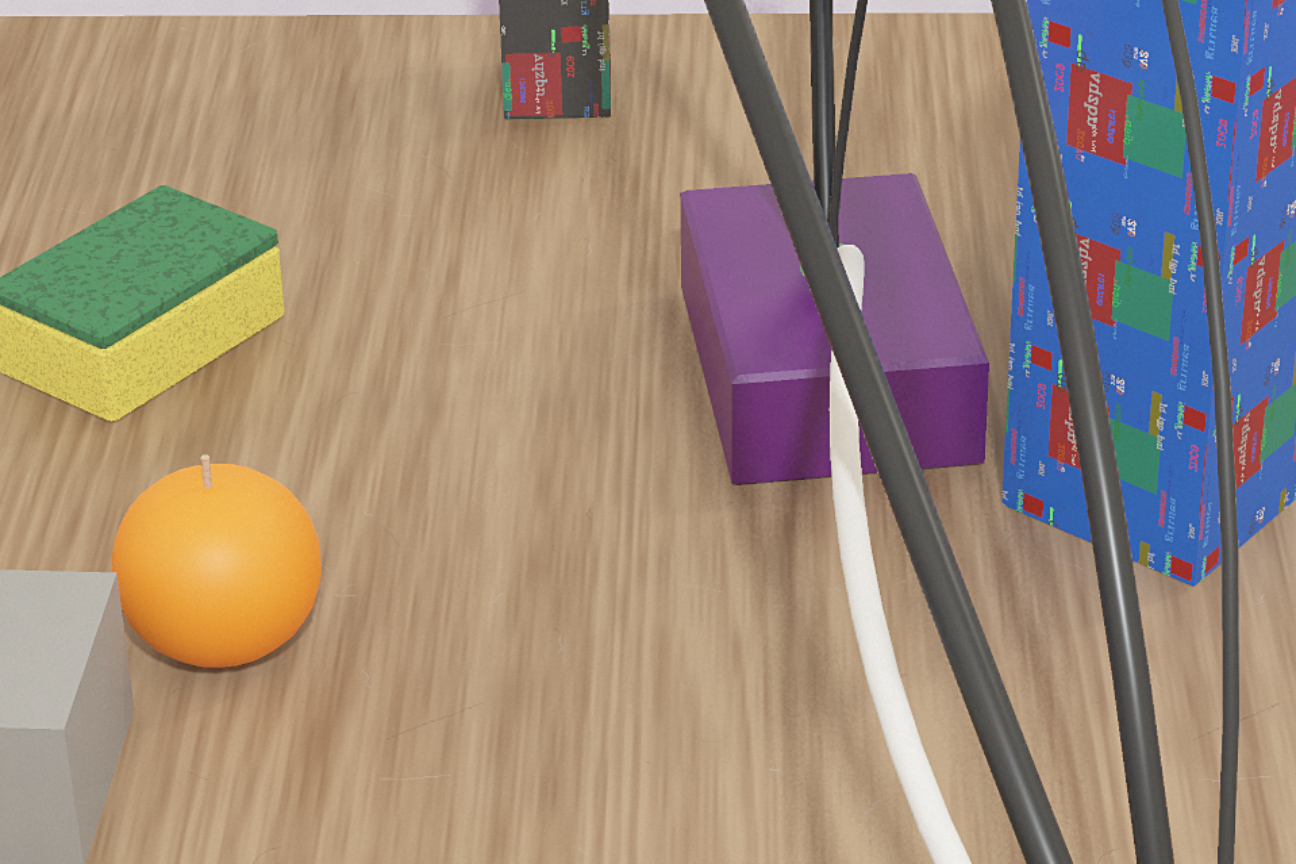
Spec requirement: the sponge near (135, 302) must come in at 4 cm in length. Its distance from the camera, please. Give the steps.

Real span ≈ 10.0 cm
Edge pixels: (10, 376), (270, 227)
Apparent span = √((270 - 10)² + (376 - 227)²) = 300 px
Focal length ≈ 3420 px
Distance from the camera = focal length · real span / apparent span = 3420 · 10.0 / 300 = 114.0 cm
